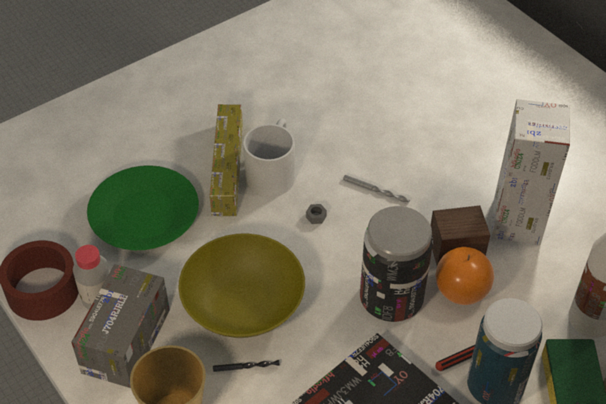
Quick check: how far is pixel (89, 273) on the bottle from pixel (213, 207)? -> Approximately 0.7 feet.
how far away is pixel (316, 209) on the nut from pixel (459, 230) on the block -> roughly 0.7 feet
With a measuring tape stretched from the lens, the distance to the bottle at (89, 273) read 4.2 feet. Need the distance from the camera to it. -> From what you told me, 4.2 feet.
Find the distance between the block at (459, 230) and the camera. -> Depth: 4.4 feet.
